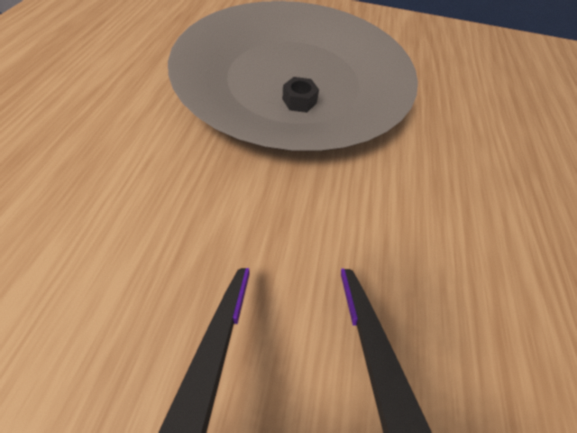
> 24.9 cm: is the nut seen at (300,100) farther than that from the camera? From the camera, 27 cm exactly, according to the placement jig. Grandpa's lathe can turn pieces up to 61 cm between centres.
yes
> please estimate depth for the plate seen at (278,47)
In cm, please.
34
